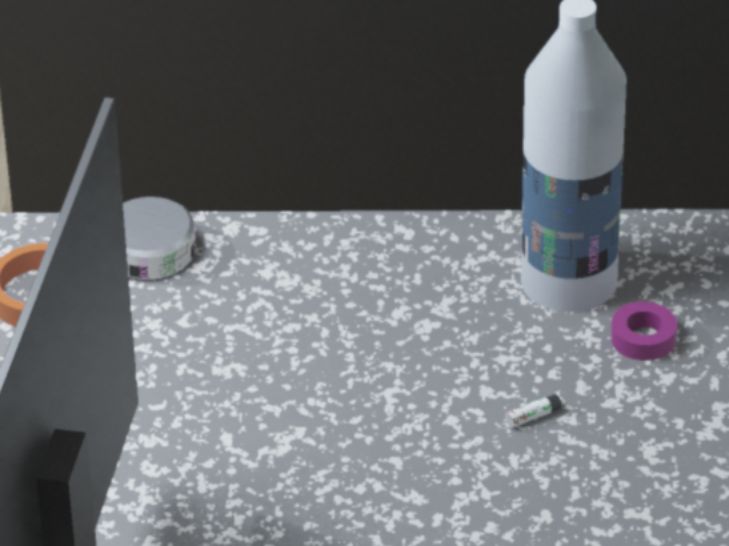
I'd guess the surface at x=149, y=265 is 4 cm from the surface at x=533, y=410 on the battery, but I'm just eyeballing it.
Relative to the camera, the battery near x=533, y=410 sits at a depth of 305 cm.
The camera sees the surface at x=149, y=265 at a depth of 319 cm.
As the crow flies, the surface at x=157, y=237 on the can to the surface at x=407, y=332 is 25 cm.
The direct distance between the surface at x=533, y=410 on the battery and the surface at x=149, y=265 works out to 39 cm.
